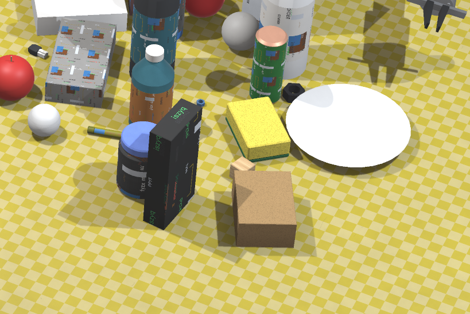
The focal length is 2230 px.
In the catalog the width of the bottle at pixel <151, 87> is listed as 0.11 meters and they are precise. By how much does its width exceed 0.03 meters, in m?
0.08 meters.
